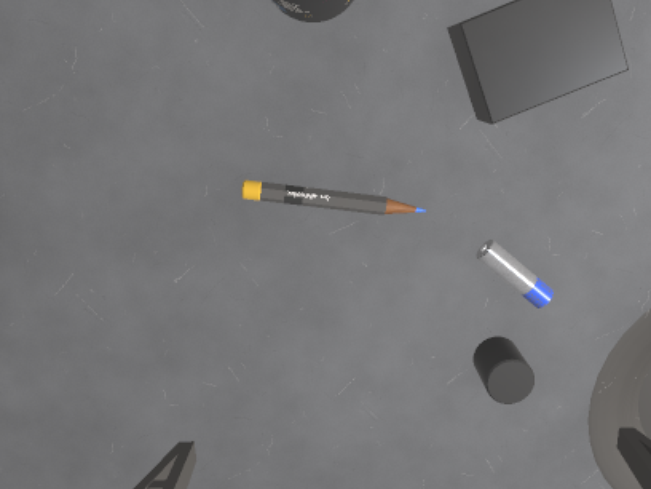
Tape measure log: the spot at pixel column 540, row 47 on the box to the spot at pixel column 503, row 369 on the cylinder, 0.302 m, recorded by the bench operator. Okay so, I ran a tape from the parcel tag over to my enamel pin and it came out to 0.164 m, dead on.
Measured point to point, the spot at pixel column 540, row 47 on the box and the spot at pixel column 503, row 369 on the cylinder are 0.302 m apart.
